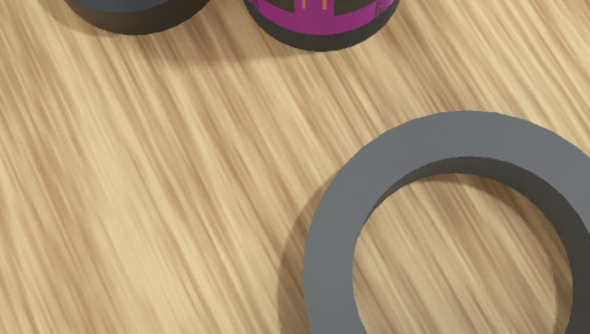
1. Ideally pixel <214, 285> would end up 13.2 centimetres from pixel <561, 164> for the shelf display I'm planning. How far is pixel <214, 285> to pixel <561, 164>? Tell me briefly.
As the crow flies, pixel <214, 285> to pixel <561, 164> is 12.2 centimetres.
